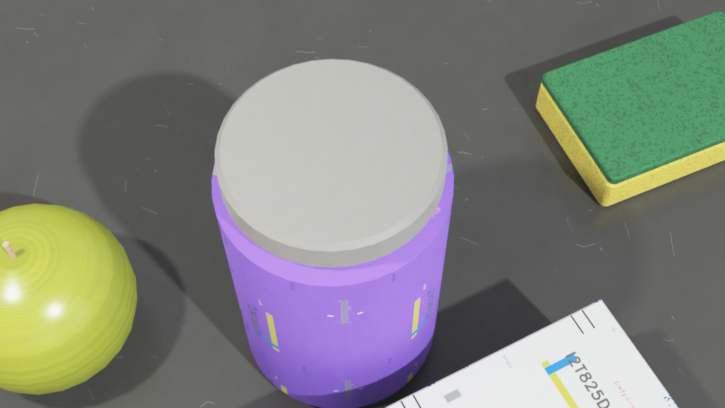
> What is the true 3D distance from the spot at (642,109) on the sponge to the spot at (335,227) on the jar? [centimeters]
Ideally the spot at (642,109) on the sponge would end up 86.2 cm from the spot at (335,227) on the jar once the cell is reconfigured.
Taking depth into account, the spot at (642,109) on the sponge and the spot at (335,227) on the jar are 23.2 centimetres apart.
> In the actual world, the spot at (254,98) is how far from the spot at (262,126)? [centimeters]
The 3D distance between the spot at (254,98) and the spot at (262,126) comes to 1.2 centimetres.
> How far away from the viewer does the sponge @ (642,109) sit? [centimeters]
The distance between the lens and the sponge @ (642,109) is 49.1 centimetres.
